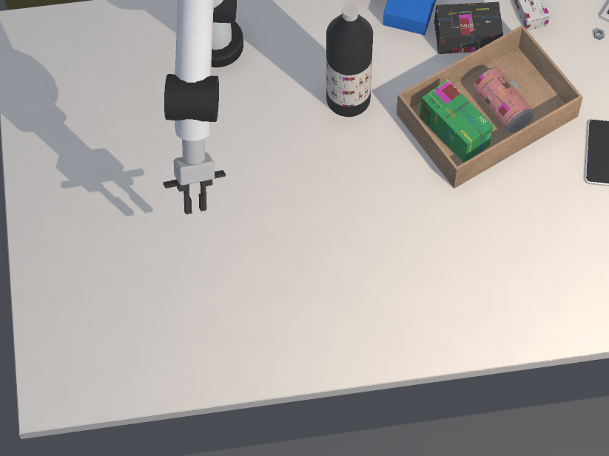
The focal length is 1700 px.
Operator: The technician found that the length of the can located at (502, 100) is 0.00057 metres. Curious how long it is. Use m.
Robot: I think there's been a mix-up: it looks like 0.13 metres, not 0.00057 metres.
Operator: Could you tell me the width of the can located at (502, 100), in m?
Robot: 0.06 metres
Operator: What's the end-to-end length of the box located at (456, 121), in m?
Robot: 0.15 metres
